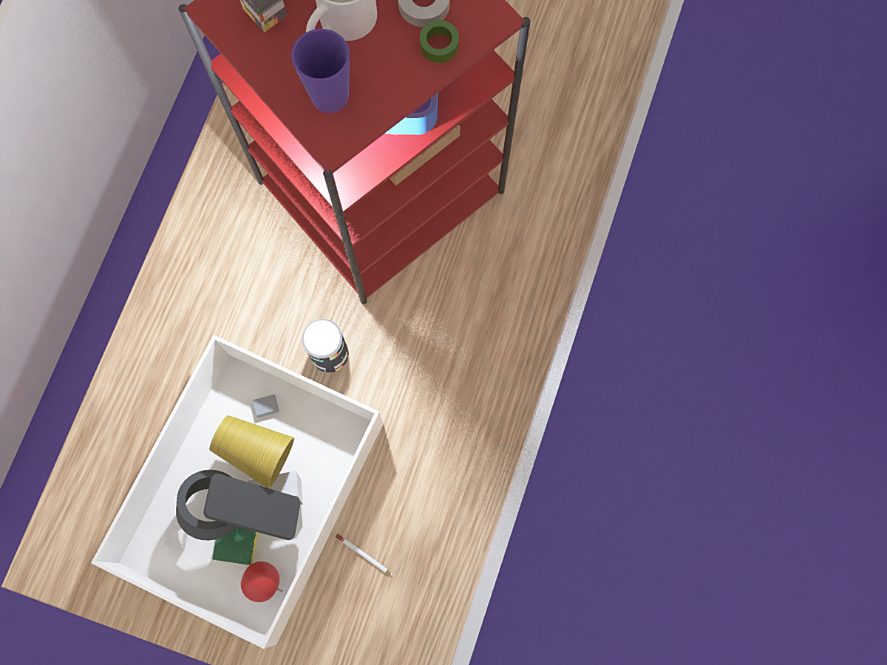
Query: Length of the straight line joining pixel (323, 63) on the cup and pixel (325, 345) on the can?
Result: Roughly 54 cm.
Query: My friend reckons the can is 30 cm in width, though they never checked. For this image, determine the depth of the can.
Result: Roughly 164 cm.
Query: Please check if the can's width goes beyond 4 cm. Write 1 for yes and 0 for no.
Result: 1
